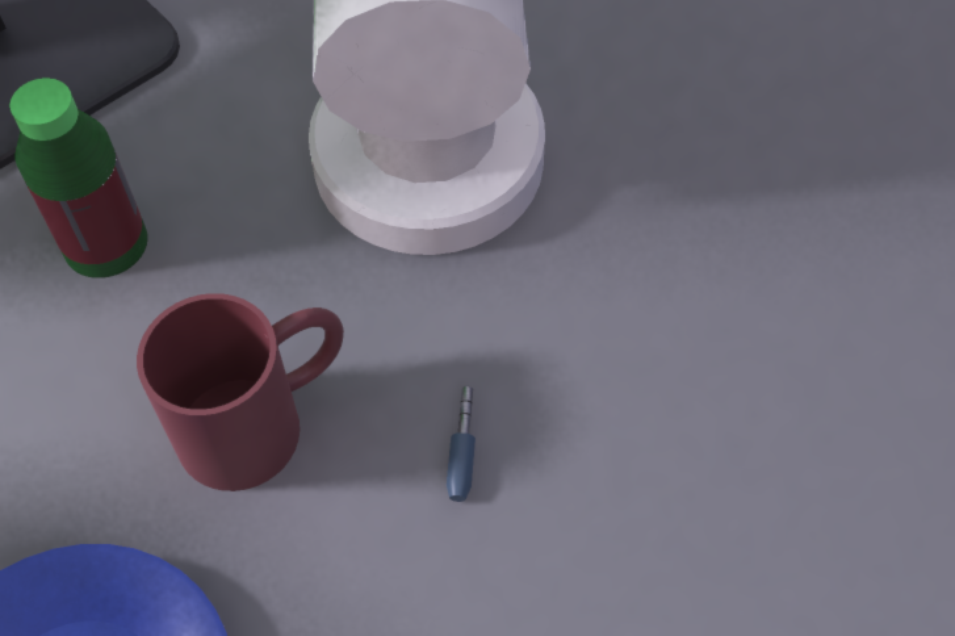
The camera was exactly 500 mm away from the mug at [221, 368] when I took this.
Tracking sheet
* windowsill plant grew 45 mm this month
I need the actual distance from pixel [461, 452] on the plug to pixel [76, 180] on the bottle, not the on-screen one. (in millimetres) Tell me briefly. Between pixel [461, 452] on the plug and pixel [76, 180] on the bottle, the distance is 177 millimetres.
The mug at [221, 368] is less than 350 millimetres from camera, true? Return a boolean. false
